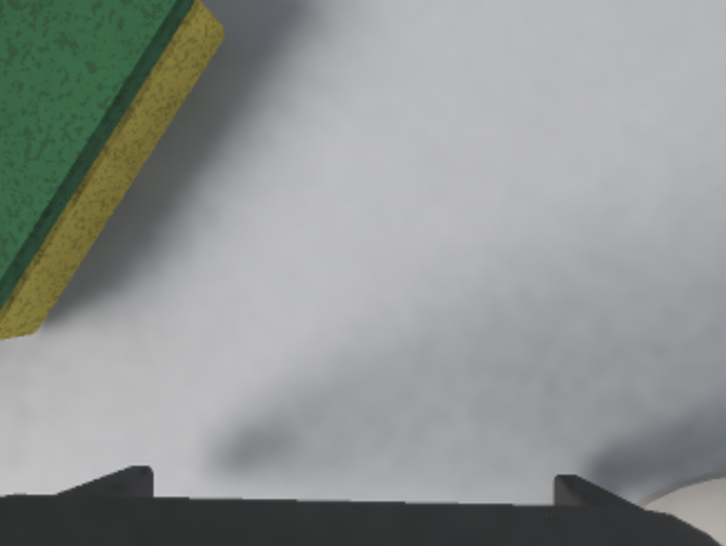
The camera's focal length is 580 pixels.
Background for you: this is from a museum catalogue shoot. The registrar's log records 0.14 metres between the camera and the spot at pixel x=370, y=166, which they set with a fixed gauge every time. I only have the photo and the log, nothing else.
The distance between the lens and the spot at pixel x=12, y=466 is 0.15 metres.
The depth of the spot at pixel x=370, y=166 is 0.14 metres.
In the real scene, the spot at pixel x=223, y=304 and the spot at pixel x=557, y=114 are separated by 0.09 metres, point to point.
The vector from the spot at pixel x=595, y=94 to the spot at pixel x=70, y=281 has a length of 0.14 metres.
